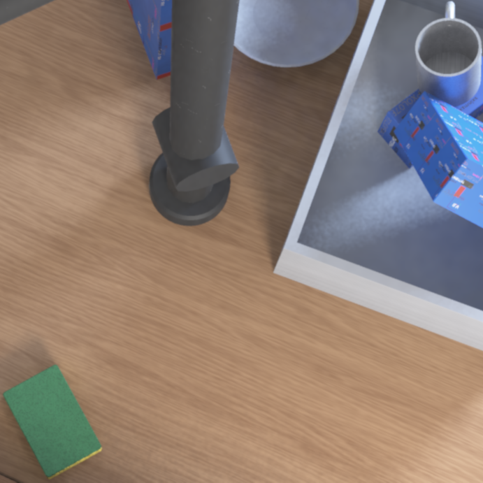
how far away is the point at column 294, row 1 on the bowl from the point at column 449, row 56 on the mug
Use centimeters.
22 cm

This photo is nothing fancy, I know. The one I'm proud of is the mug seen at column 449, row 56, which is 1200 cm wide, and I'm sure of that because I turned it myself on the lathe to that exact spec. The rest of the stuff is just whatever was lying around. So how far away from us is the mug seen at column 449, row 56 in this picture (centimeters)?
174 cm

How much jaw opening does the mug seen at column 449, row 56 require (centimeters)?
Roughly 7 cm. The 1200 cm figure must have the wrong number or unit.

